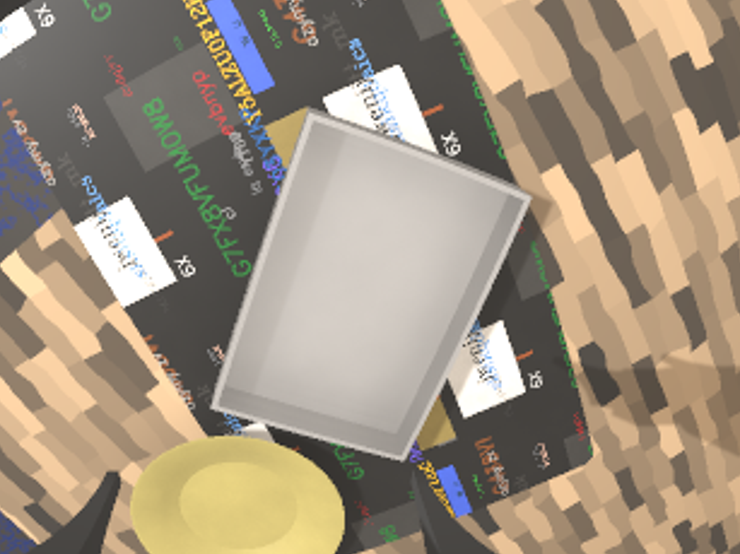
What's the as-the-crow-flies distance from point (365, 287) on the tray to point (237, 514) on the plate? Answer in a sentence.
Point (365, 287) on the tray and point (237, 514) on the plate are 210 millimeters apart.
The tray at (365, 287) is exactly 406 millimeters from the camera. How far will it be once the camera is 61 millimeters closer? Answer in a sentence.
That comes to 345 millimeters.
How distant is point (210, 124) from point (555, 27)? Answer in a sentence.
A string stretched from point (555, 27) to point (210, 124) would measure 217 millimeters.
